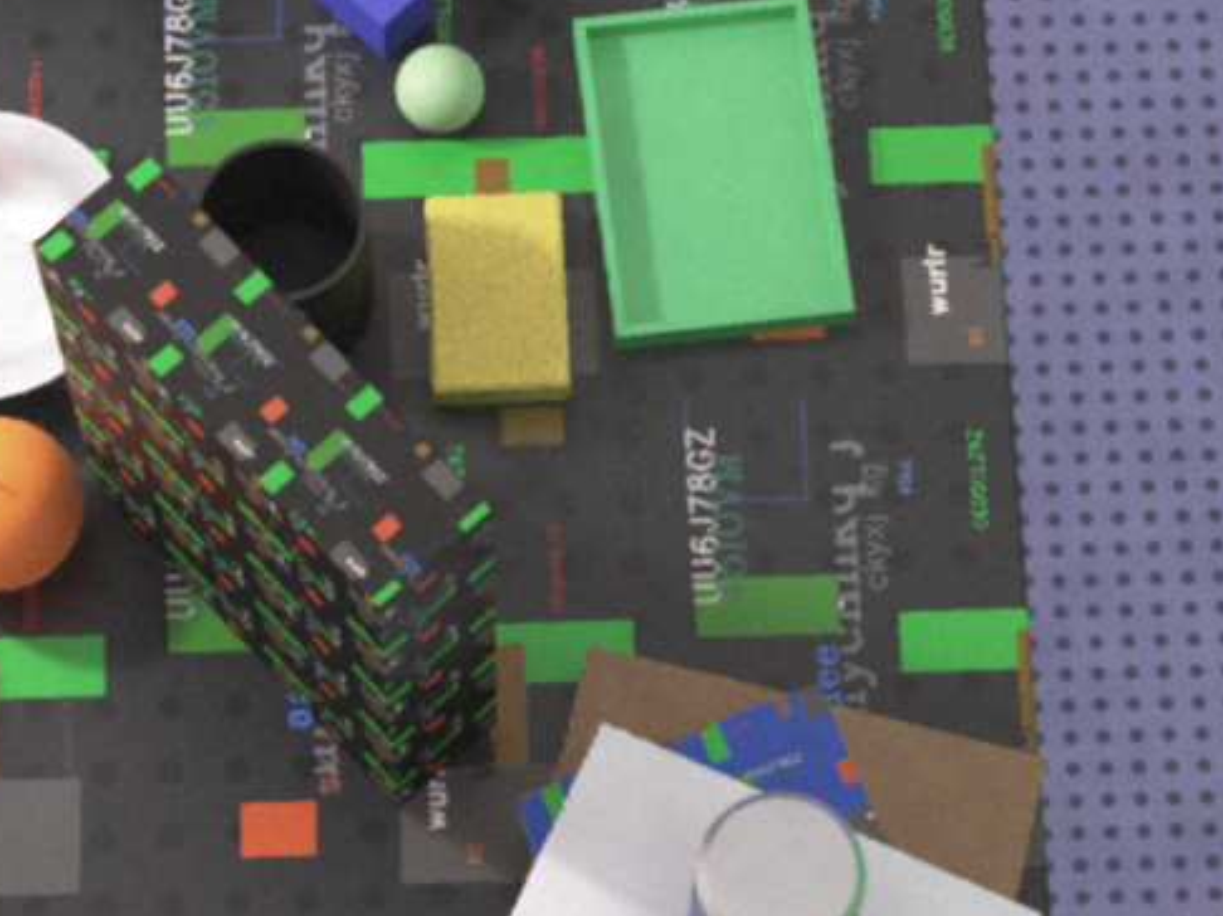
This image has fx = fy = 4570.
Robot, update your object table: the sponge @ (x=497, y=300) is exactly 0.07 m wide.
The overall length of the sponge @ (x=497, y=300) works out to 0.11 m.
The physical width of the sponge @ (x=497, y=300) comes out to 0.07 m.
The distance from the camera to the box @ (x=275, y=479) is 2.03 m.
